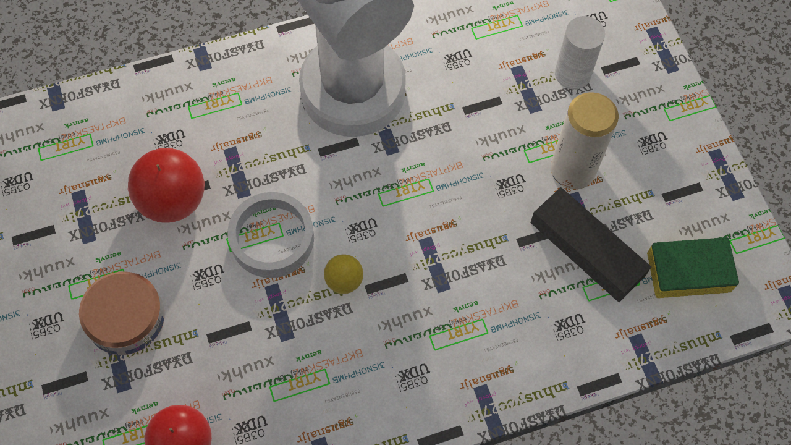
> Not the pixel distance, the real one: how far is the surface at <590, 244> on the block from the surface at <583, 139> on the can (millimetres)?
122 mm.
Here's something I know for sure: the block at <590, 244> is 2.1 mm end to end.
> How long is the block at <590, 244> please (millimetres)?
That 2.1 mm doesn't fit this picture. I'd estimate 134 mm.
